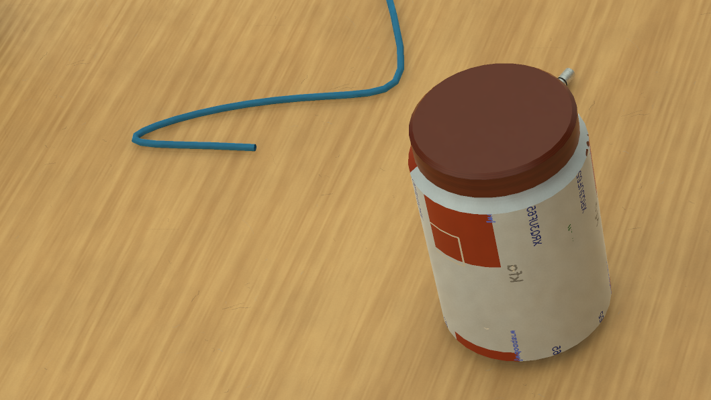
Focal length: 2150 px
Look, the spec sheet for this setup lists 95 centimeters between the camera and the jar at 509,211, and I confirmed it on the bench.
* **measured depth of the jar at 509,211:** 95 centimeters
